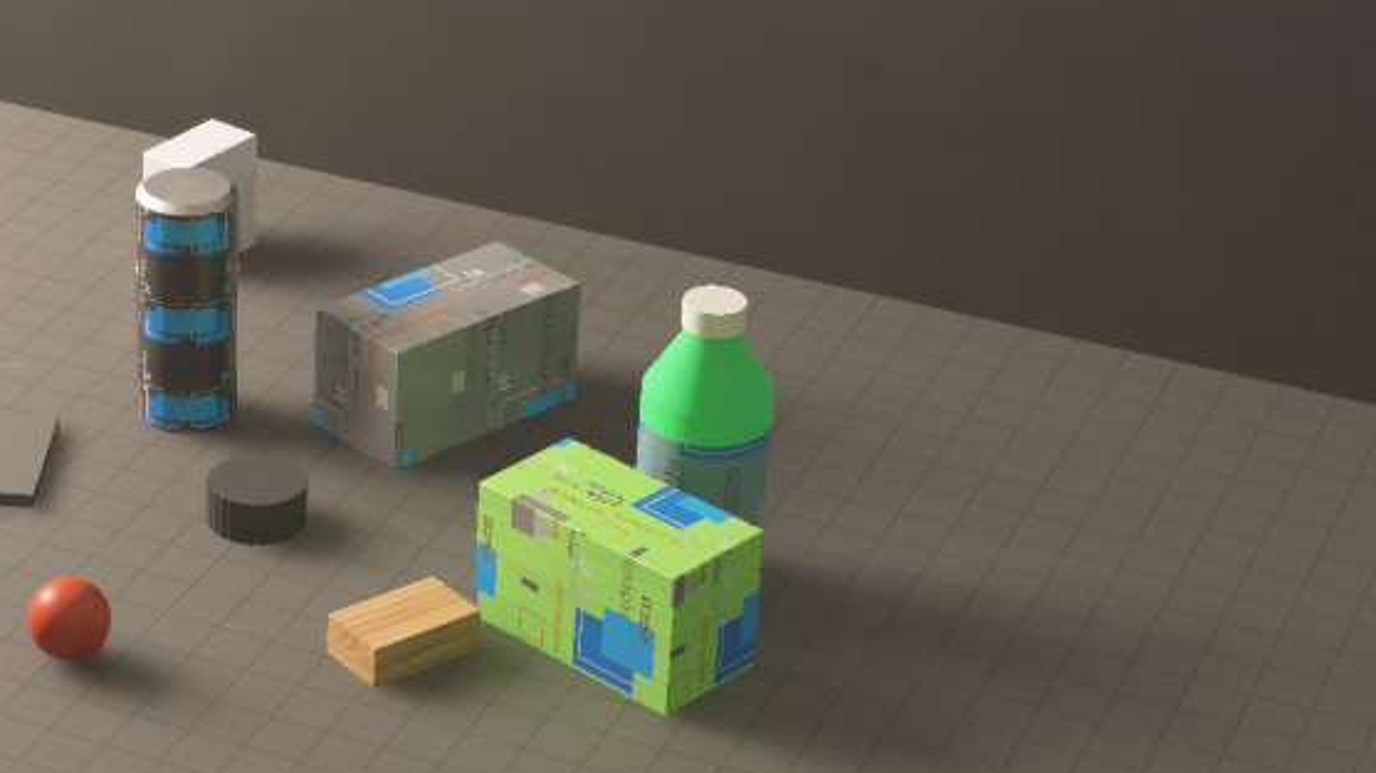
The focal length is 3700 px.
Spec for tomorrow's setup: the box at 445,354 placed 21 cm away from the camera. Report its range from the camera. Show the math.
Physical span ~ 9.1 cm
Opposite edges: (416, 273), (477, 435)
Span in pixels = sqrt((477 - 416)**2 + (435 - 273)**2) = 173 px
Distance from the camera = focal length * physical span / span in pixels = 3700 * 9.1 / 173 = 194.6 cm
